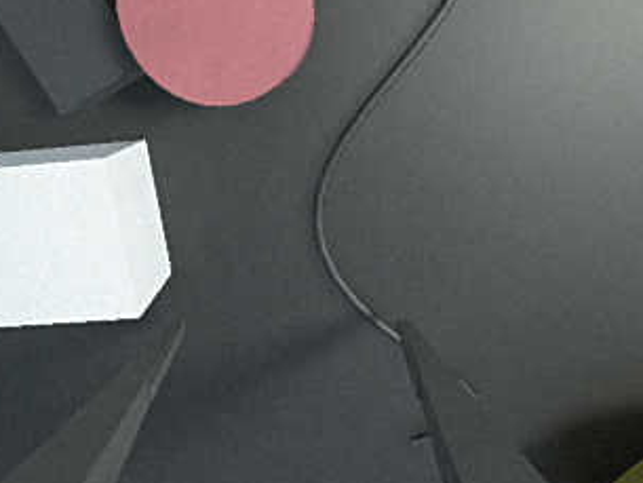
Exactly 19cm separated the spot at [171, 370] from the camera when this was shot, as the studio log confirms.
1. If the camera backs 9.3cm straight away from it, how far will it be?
28.3cm
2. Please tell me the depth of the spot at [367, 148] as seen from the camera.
roughly 15.8cm
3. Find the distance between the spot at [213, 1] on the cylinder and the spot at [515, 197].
roughly 11.2cm
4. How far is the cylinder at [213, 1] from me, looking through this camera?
roughly 11.6cm
